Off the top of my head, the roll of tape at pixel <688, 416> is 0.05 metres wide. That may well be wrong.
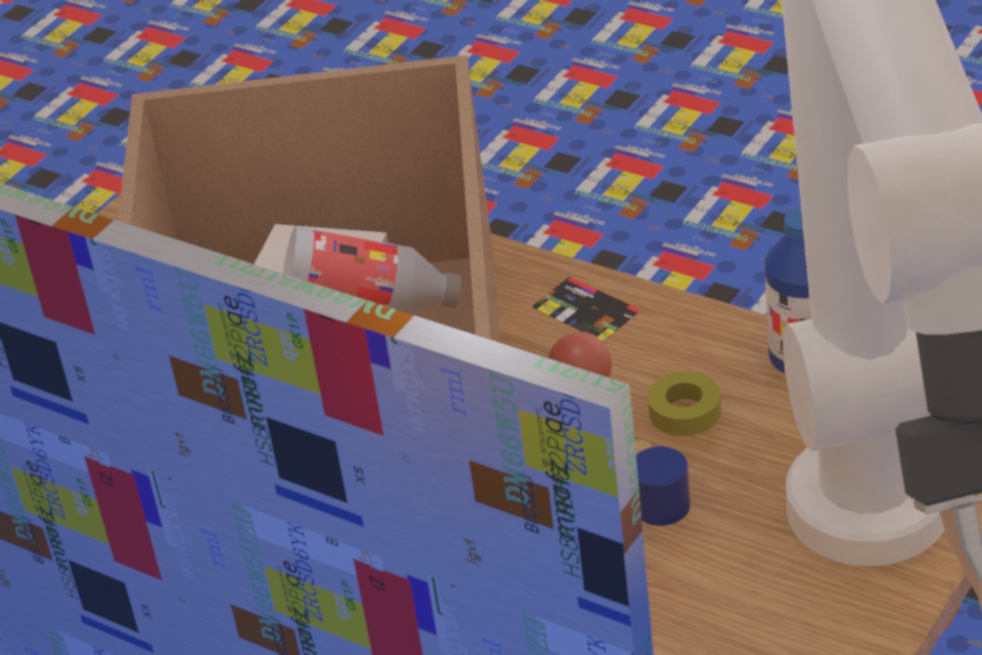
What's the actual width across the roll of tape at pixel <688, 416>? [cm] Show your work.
Distance: about 204.6 cm
Edge pixels: (648, 403), (720, 403)
Span in the image = 720 - 648 = 72 px
Focal length: about 2400 px
Physical span = distance * span in the image / focal length = 204.6 * 72 / 2400 = 6.1 cm
